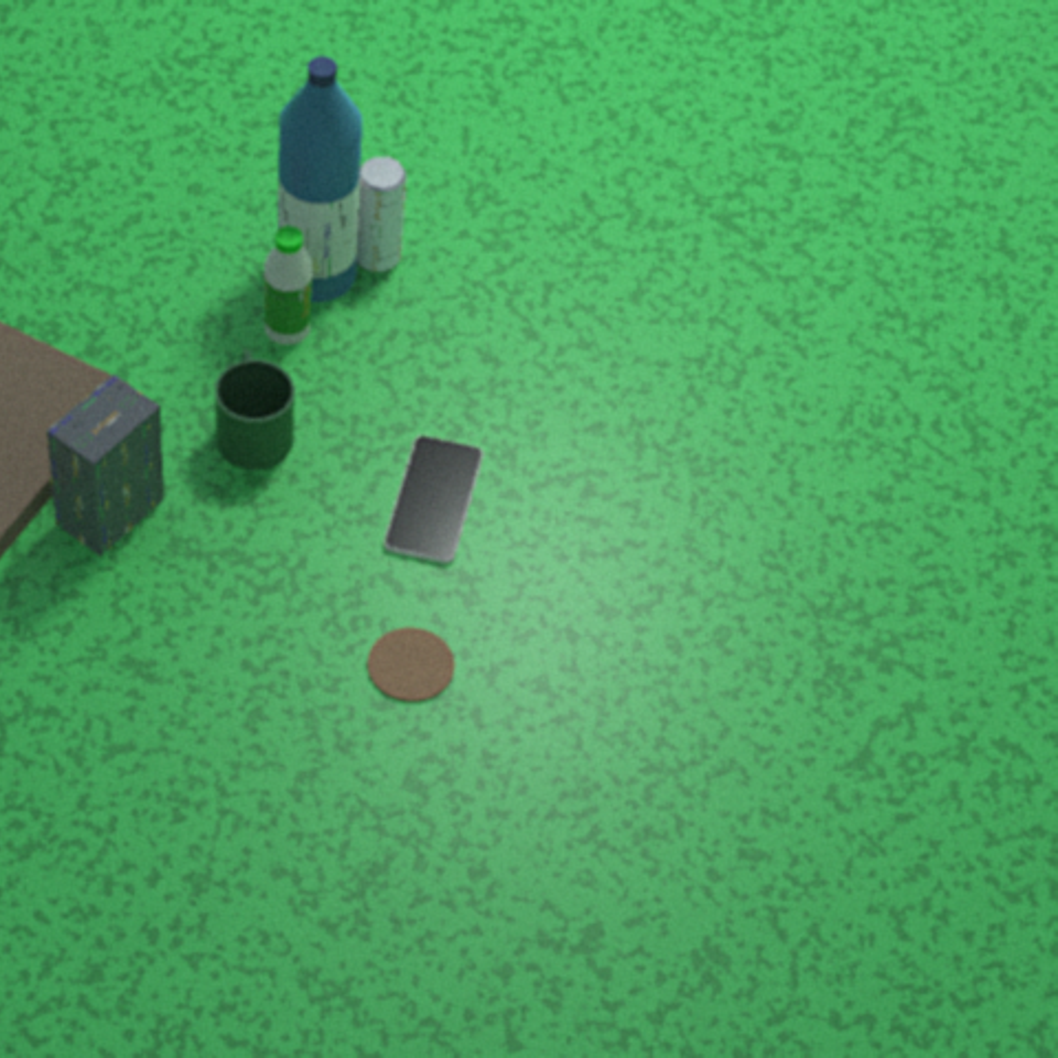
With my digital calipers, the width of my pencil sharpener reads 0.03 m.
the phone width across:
0.07 m.
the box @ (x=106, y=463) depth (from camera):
2.62 m.
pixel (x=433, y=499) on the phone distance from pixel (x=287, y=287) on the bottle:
0.28 m.
